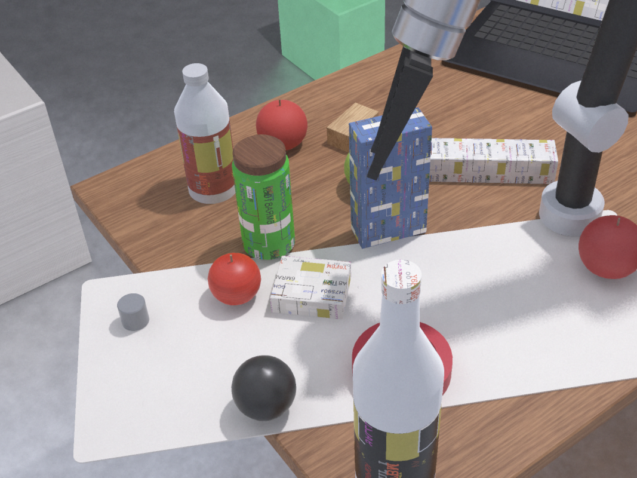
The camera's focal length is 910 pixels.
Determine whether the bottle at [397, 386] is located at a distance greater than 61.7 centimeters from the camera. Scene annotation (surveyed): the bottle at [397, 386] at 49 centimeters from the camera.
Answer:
no
